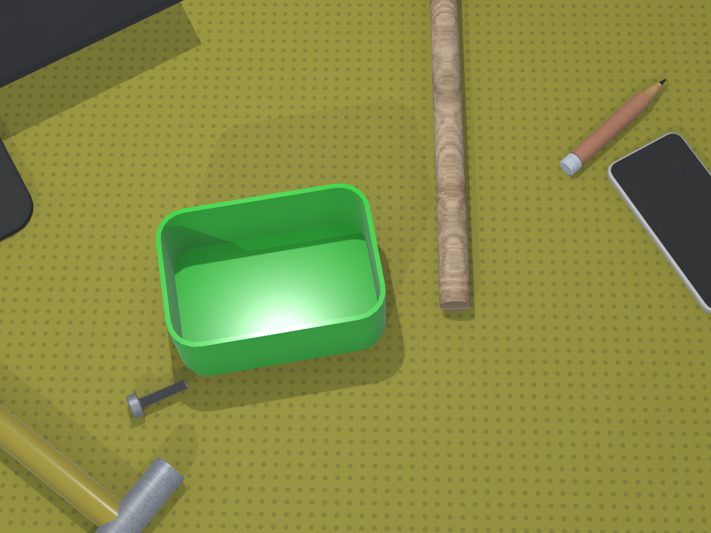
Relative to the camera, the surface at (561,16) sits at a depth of 112.5 centimetres.
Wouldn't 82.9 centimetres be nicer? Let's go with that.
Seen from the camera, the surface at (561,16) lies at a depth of 112.5 centimetres.
